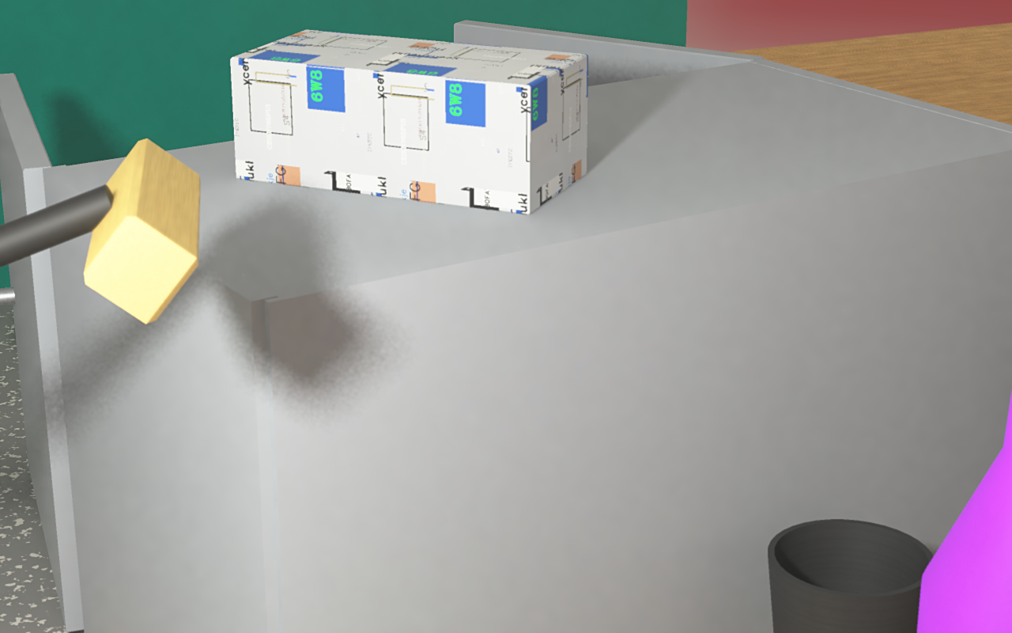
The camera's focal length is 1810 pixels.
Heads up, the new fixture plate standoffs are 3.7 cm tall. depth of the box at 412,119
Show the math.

Real size ~ 16.1 cm
Opposite edges: (232, 106), (586, 137)
Size in pixels = sqrt((586 - 232)**2 + (137 - 106)**2) = 355 px
Distance = focal length * real size / size in pixels = 1810 * 16.1 / 355 = 82.1 cm
